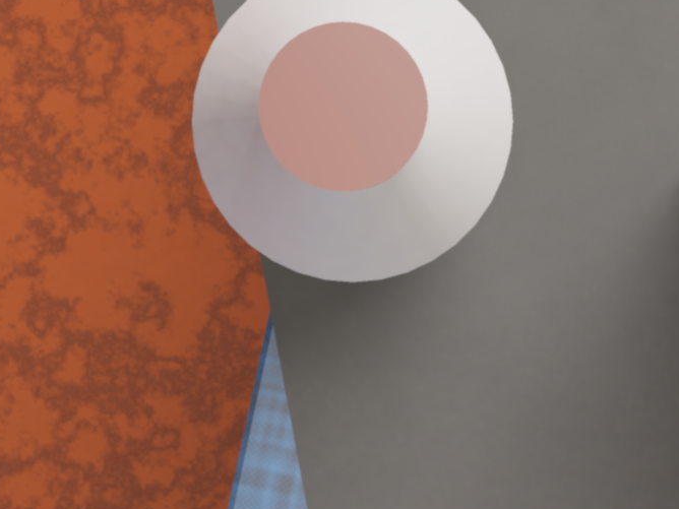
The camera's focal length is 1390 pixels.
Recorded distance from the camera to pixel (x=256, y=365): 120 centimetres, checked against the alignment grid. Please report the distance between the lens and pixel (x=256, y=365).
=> 120 centimetres.
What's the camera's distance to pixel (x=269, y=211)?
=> 29.3 centimetres.
